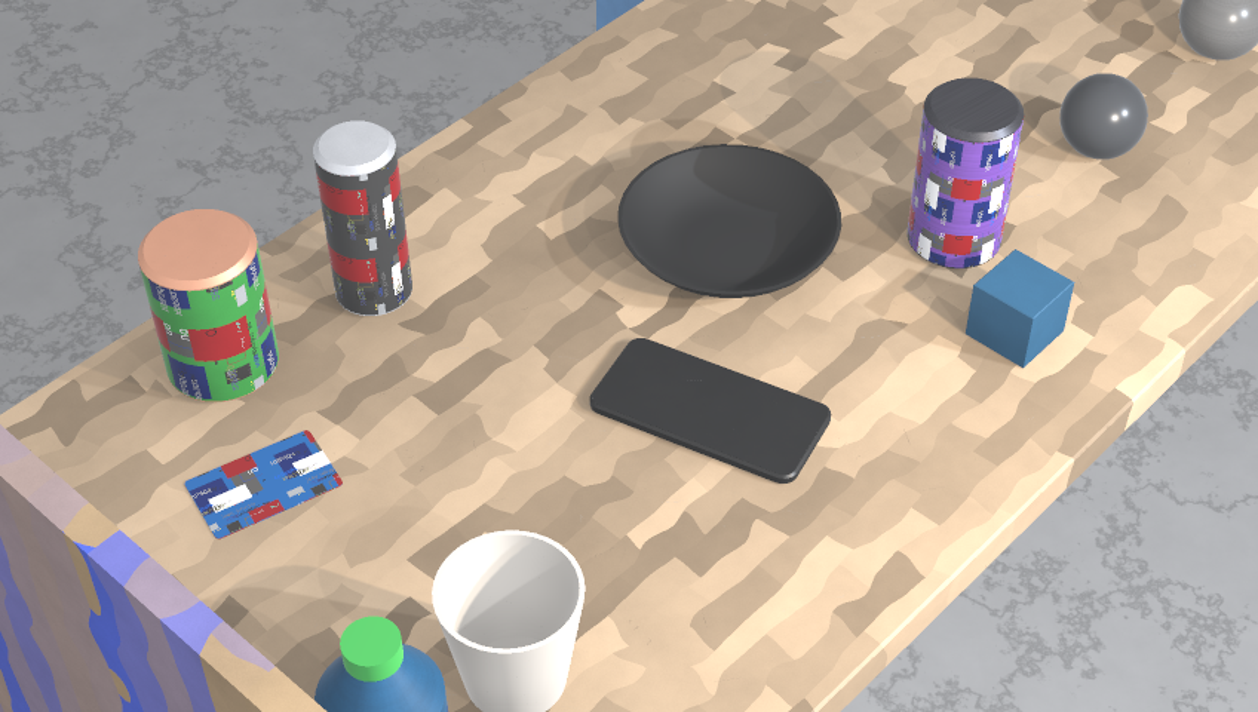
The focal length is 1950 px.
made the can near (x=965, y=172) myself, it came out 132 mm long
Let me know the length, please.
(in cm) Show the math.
Physical size = 13.2 cm (given)
No estimate is needed, so the answer is 13.2 cm.
